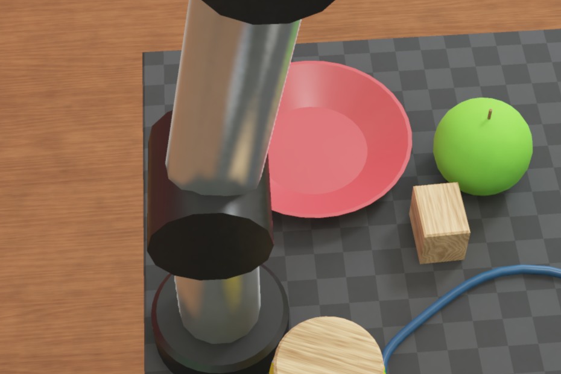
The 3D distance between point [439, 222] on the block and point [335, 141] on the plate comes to 13 centimeters.
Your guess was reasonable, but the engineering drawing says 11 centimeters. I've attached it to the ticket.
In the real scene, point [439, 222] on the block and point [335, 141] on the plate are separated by 11 centimeters, point to point.
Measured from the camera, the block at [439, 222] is 73 centimeters away.
